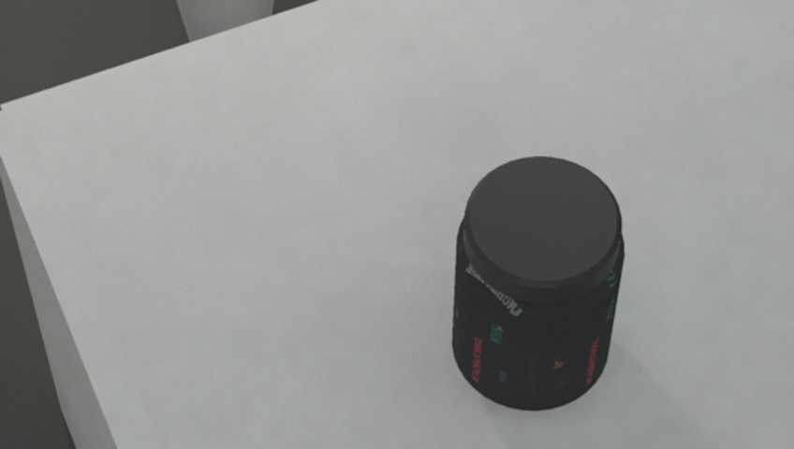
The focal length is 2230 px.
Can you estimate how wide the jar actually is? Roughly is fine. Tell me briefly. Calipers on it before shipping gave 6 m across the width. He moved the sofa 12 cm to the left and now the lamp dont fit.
About 6 cm, going by the photo. Is 6 m a typo?
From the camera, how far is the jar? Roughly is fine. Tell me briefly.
The depth is 81 cm.
